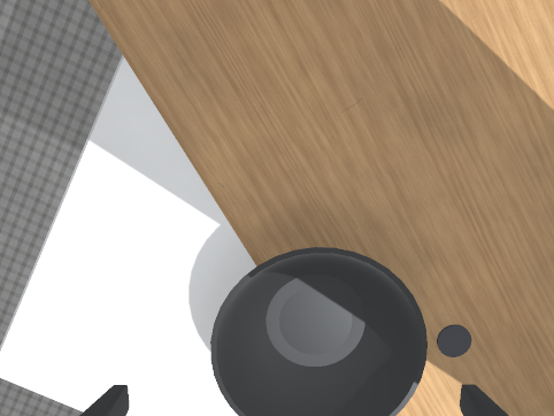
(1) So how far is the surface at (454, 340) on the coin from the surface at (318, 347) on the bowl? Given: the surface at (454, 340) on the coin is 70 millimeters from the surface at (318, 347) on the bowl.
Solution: 70 millimeters
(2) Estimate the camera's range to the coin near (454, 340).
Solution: 219 millimeters
